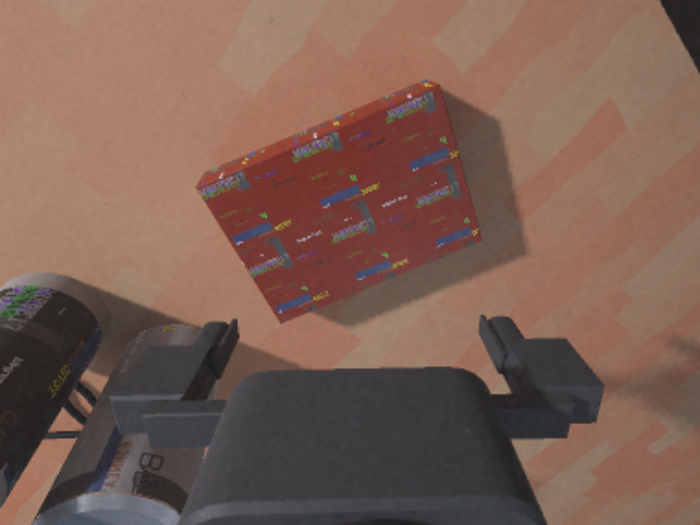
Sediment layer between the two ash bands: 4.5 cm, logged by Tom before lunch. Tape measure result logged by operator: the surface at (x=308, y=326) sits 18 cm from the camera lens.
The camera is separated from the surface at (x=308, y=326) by 18 cm.
